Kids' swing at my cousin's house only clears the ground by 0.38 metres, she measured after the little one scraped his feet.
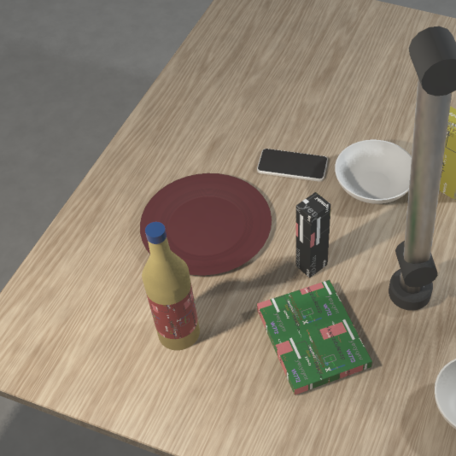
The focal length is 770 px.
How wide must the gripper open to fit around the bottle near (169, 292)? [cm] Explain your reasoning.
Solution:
Distance from the camera ~ 125.0 cm
Opposite edges: (146, 291), (190, 280)
Size in the image = sqrt((190 - 146)**2 + (291 - 280)**2) = 45 px
Actual size = distance from the camera * size in the image / focal length = 125.0 * 45 / 770 = 7.3 cm
